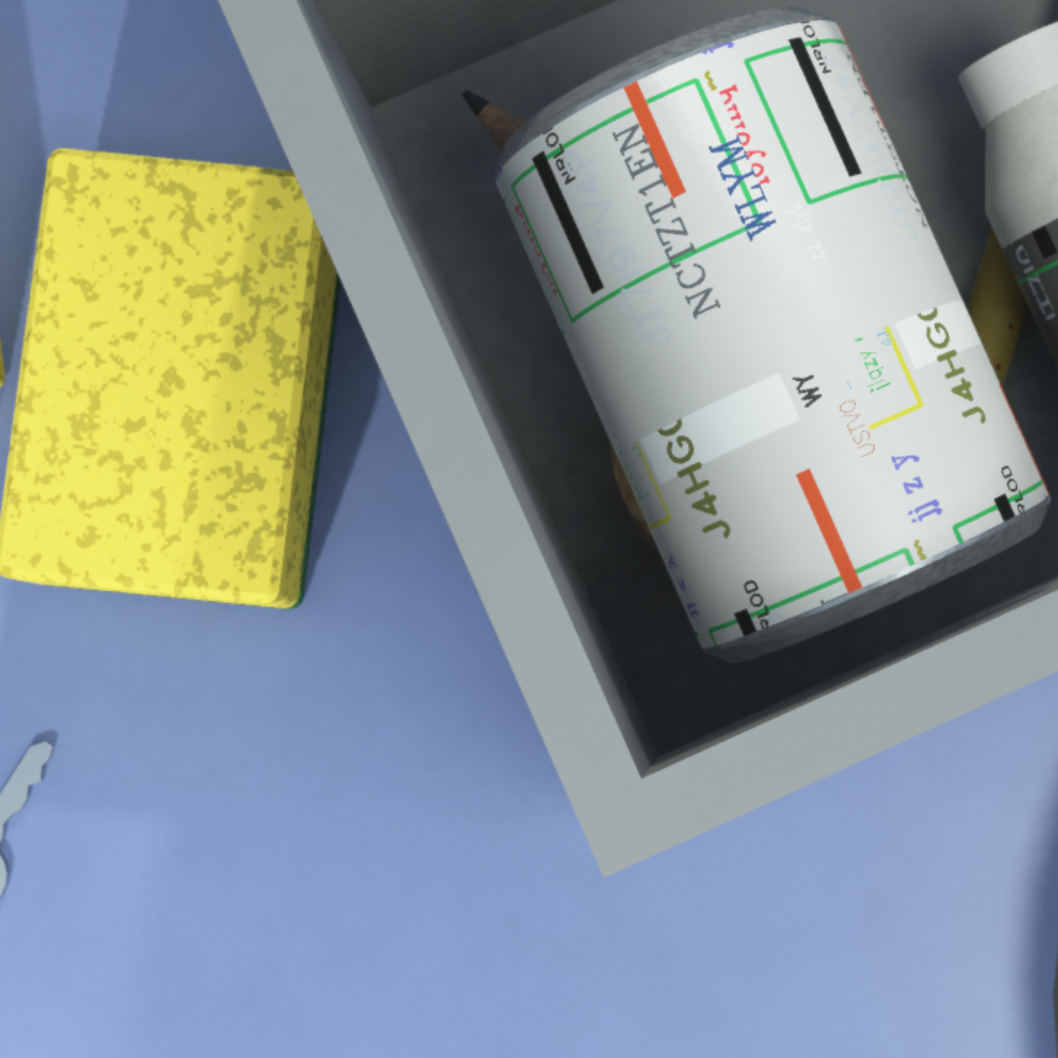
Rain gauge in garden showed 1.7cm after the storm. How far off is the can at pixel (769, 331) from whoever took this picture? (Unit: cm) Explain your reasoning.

True size ≈ 7.2 cm
Endpoints: (595, 404), (940, 251)
Size in the image = √((940 - 595)² + (404 - 251)²) = 377 px
Focal length ≈ 2170 px
Depth = focal length × true size / size in the image = 2170 × 7.2 / 377 = 41.4 cm
